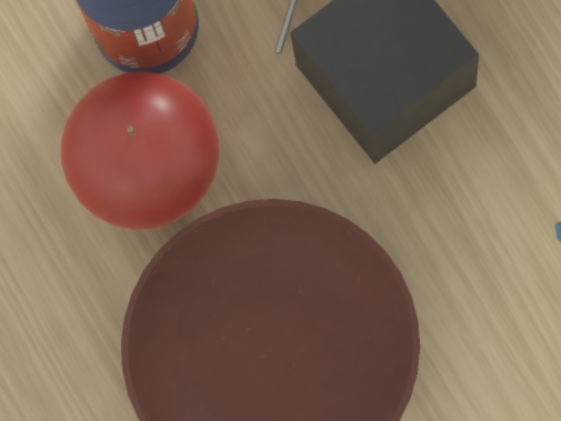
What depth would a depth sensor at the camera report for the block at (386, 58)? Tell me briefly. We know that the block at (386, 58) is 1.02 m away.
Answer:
Using the given value, 1.02 m.
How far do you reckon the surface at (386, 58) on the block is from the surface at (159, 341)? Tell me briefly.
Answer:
0.14 m
